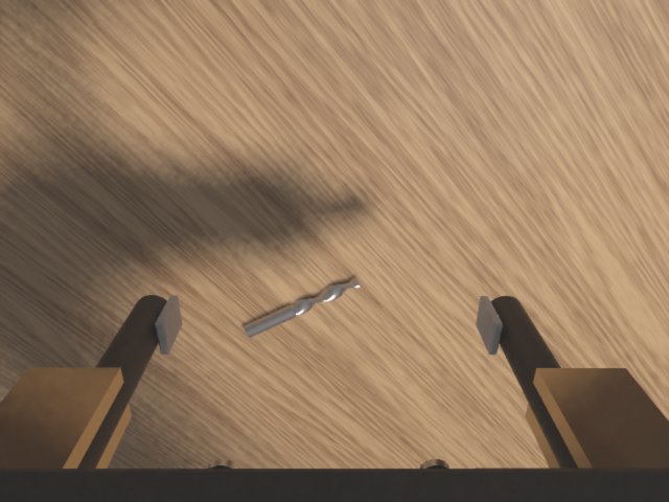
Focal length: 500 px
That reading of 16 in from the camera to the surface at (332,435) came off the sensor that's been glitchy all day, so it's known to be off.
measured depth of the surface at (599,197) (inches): 9.6
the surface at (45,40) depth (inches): 8.3
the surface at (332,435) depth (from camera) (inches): 12.5
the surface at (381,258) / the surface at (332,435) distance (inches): 5.1
